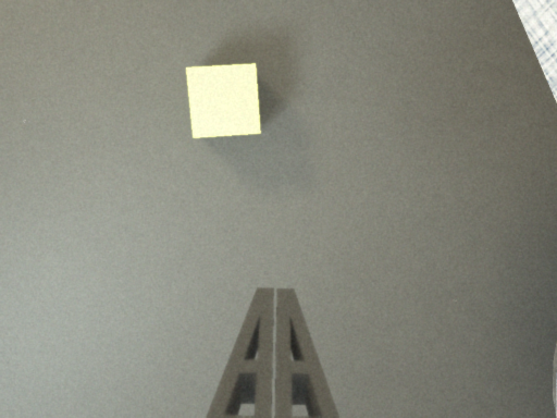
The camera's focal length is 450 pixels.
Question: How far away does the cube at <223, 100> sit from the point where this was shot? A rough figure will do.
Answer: 16 centimetres

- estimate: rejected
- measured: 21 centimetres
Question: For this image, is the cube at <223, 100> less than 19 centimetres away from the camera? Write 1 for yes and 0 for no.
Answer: 0

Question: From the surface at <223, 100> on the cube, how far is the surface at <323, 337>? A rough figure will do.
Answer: 15 centimetres

